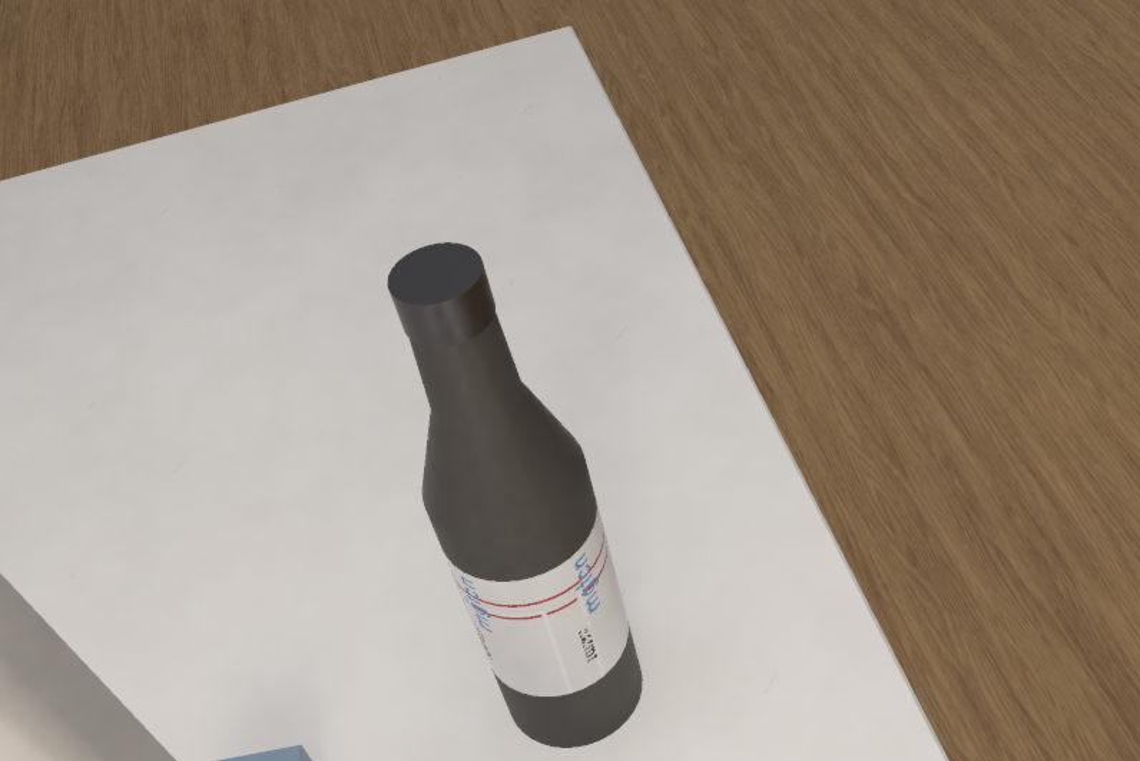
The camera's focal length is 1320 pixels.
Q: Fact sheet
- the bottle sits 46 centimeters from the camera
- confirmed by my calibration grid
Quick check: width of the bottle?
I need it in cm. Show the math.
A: Depth = 46.0 cm (as stated)
Opposite edges: (433, 524), (586, 463)
Size in pixels = sqrt((586 - 433)**2 + (524 - 463)**2) = 165 px
Physical size = depth * size in pixels / focal length = 46.0 * 165 / 1320 = 5.8 cm
